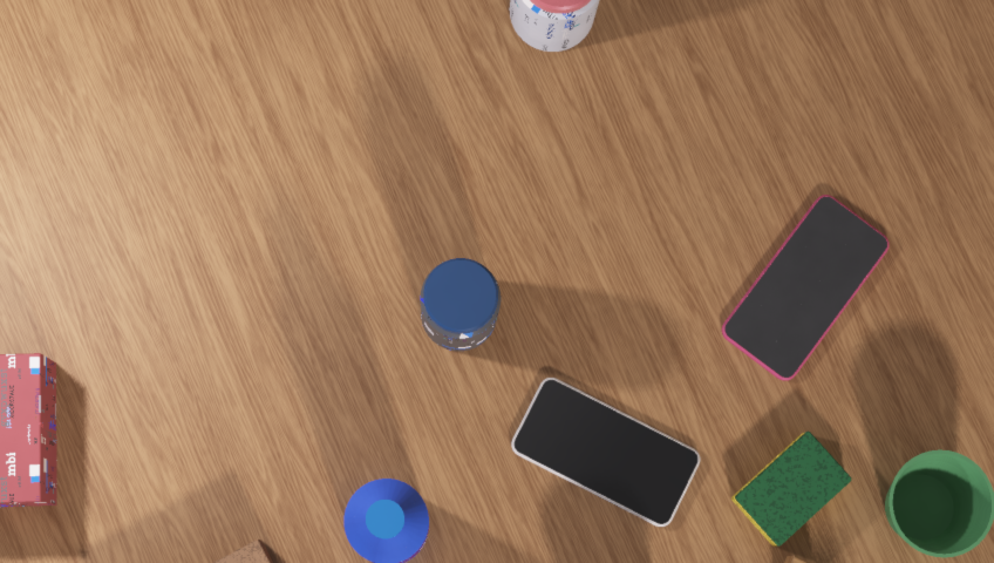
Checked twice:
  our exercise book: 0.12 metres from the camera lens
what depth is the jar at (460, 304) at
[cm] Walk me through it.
True size: about 6.3 cm
Opposite edges: (421, 304), (499, 304)
Size in the image = 499 - 421 = 78 px
Focal length: about 2030 px
Distance = focal length * true size / size in the image = 2030 * 6.3 / 78 = 164.0 cm
